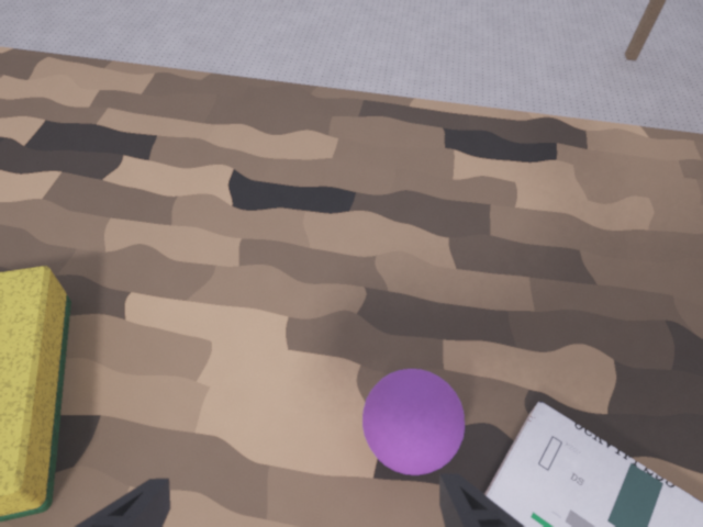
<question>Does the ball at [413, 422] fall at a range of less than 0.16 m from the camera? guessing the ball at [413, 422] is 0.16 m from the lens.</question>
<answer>no</answer>
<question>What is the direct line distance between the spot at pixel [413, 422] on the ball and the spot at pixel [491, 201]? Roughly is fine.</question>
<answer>roughly 0.18 m</answer>
